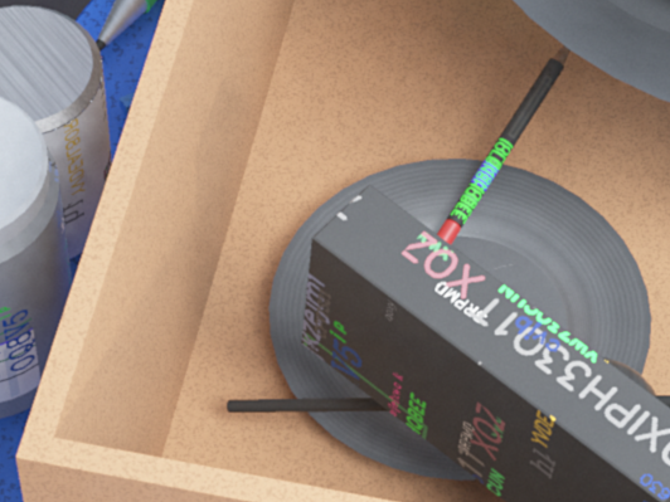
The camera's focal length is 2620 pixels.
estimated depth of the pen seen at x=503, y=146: 1250 mm
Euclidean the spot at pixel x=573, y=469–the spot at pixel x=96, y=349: 196 mm
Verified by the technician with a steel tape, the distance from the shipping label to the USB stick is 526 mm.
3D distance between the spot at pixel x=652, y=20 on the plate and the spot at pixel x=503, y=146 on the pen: 143 mm
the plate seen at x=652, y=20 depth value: 1128 mm
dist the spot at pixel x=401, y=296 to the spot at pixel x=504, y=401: 59 mm
